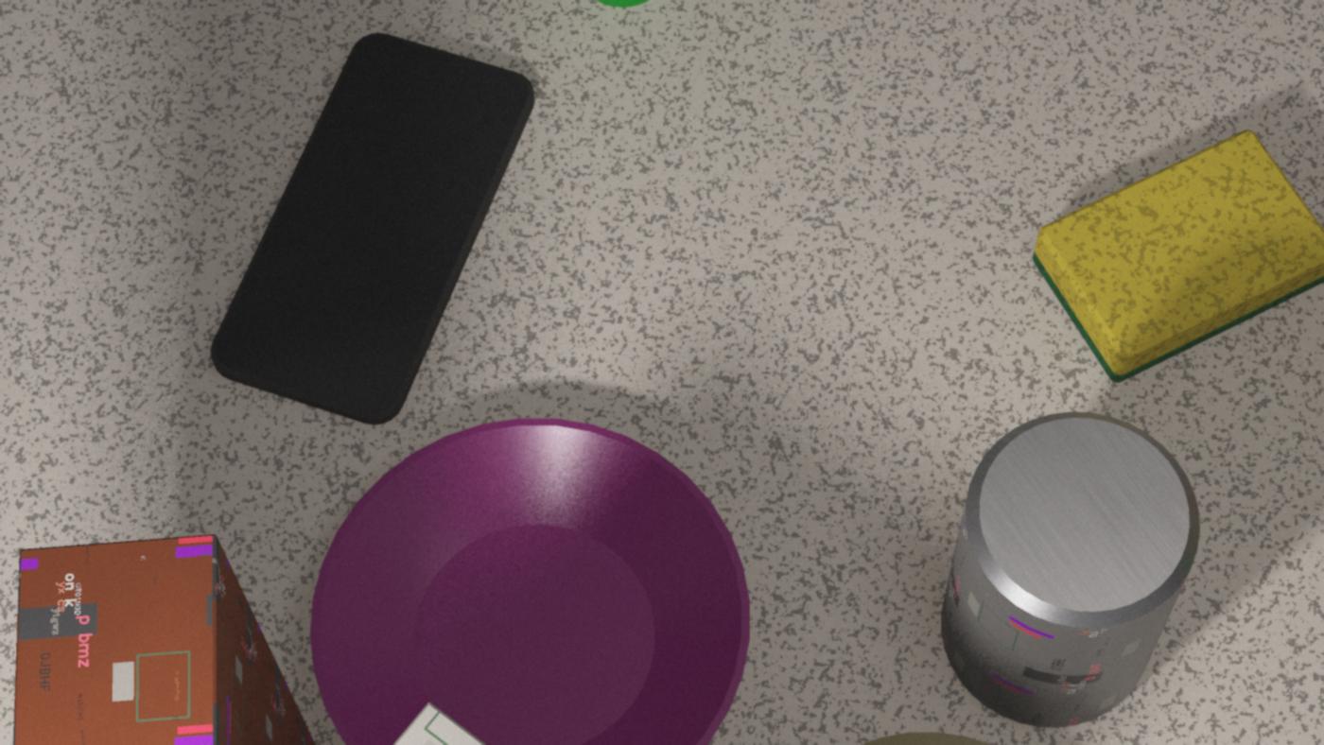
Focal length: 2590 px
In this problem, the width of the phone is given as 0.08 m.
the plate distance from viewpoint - 0.96 m.
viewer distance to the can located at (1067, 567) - 0.84 m.
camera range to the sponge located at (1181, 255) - 0.99 m.
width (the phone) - 0.08 m.
